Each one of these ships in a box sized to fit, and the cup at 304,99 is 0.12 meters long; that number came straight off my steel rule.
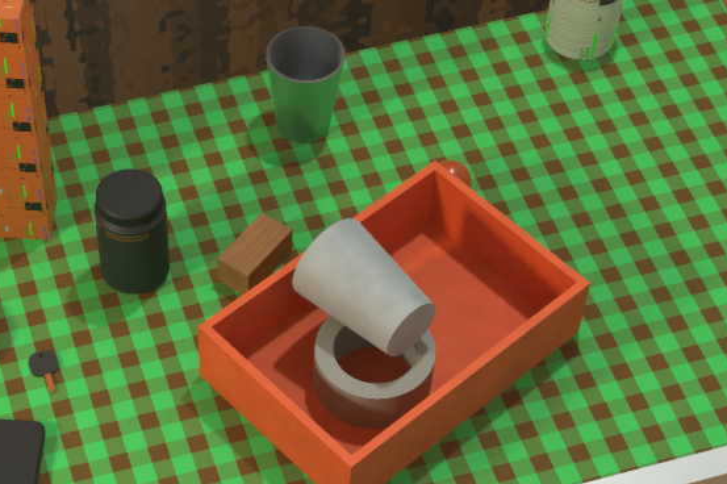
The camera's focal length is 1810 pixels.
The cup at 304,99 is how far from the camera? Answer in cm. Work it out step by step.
Physical span ≈ 12.0 cm (your figure)
Endpoints: (305, 26), (305, 142)
Span in the image = 142 - 26 = 116 px
Depth = focal length × physical span / span in the image = 1810 × 12.0 / 116 = 187.2 cm
